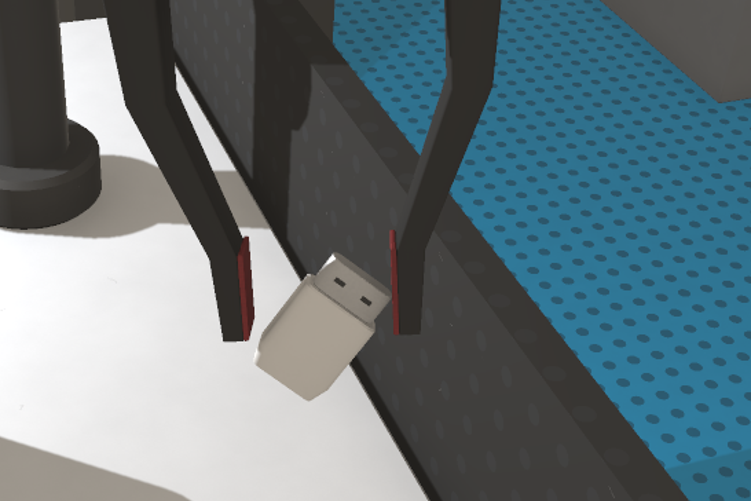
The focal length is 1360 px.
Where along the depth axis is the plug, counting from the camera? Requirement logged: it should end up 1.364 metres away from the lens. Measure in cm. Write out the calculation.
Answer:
Physical size ≈ 3.9 cm
Edges: (279, 382), (364, 273)
Size in the image = sqrt((364 - 279)^2 + (382 - 273)^2) = 138 px
Distance from the camera = focal length * physical size / size in the image = 1360 * 3.9 / 138 = 38.4 cm
